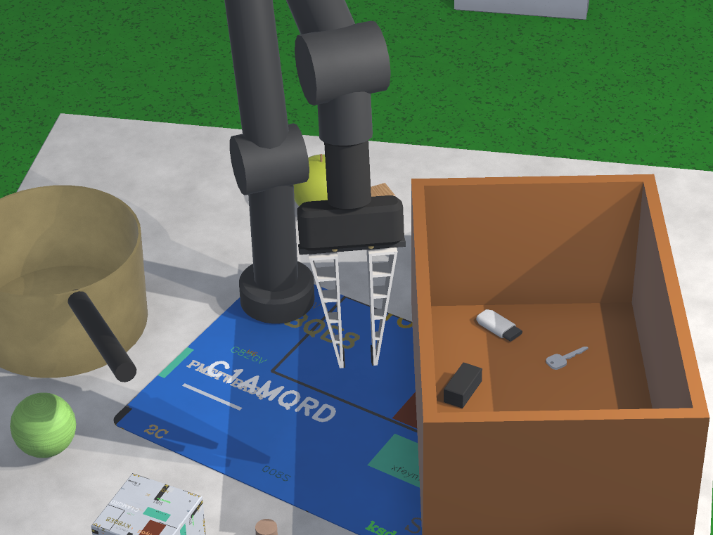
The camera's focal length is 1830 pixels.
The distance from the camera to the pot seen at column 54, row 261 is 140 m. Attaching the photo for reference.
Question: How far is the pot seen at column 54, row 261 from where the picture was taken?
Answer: I think there's been a mix-up: it looks like 2.13 m, not 140 m.

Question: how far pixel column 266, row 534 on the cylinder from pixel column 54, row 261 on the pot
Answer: 0.52 m

